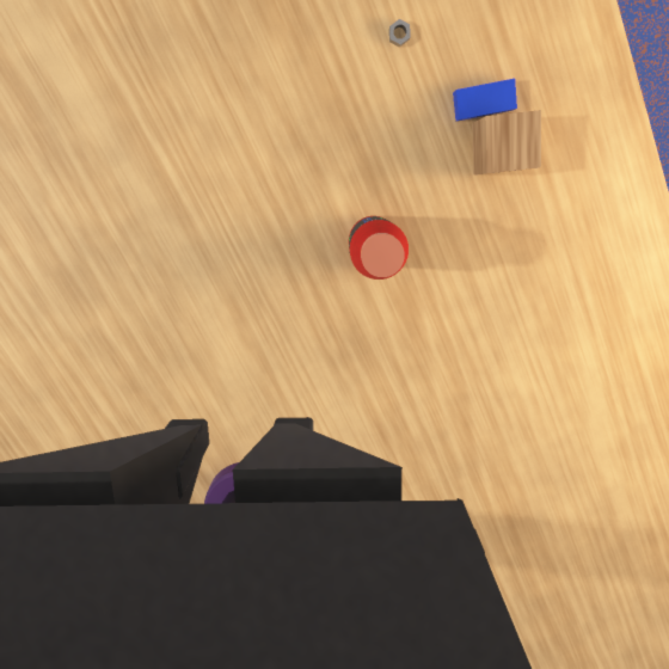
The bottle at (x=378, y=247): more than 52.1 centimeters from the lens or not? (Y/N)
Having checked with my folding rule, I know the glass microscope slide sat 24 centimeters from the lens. N
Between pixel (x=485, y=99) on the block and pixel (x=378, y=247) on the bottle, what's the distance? 17.3 centimeters
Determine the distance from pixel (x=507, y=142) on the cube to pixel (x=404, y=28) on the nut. 12.6 centimeters
